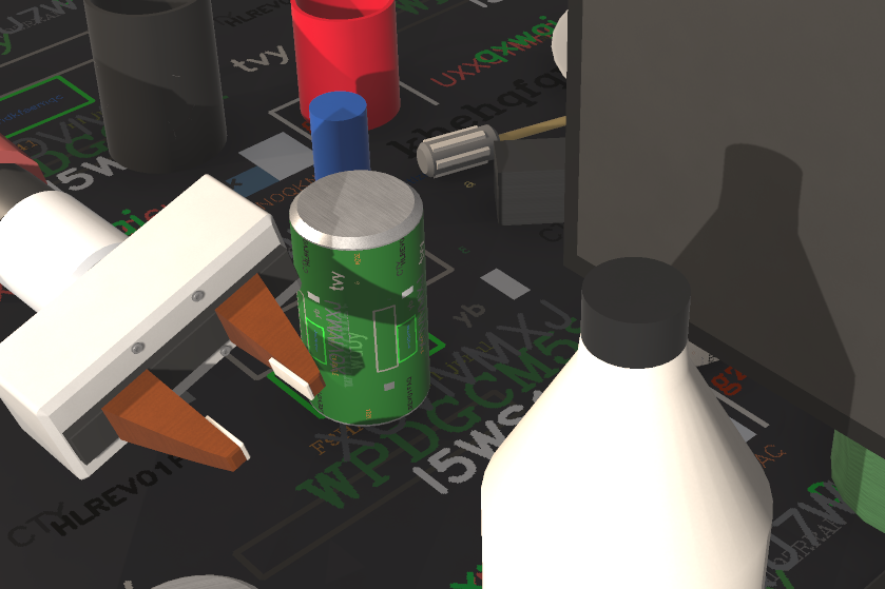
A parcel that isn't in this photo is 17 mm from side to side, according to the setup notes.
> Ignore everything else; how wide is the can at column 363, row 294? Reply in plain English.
The can at column 363, row 294 measures 64 mm across.
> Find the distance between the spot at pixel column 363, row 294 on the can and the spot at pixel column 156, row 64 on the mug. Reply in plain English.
From the spot at pixel column 363, row 294 on the can to the spot at pixel column 156, row 64 on the mug it is 282 mm.
